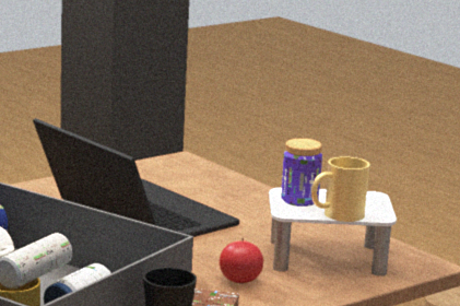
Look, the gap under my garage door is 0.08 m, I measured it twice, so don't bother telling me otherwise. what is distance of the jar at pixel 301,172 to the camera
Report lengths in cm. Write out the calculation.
Actual span ≈ 6.4 cm
Opposite edges: (283, 171), (319, 173)
Apparent span = √((319 − 283)² + (173 − 171)²) = 36 px
Focal length ≈ 1420 px
Distance = focal length × actual span / apparent span = 1420 × 6.4 / 36 = 252.4 cm
